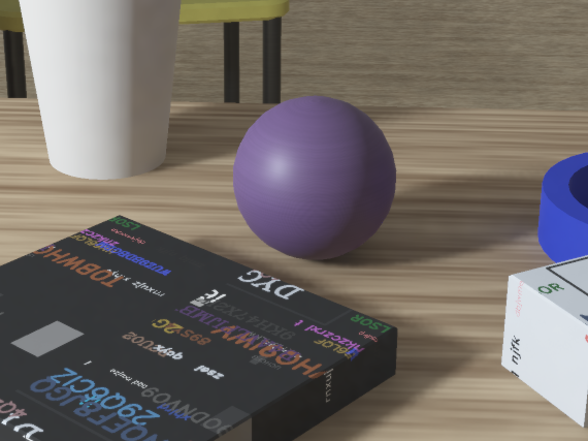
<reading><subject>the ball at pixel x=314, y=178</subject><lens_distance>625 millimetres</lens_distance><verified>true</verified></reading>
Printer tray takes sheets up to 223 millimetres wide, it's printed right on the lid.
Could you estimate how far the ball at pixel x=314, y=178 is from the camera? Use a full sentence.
The range from the camera to the ball at pixel x=314, y=178 is 625 millimetres.
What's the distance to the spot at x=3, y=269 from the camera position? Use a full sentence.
Seen from the camera, the spot at x=3, y=269 lies at a depth of 608 millimetres.
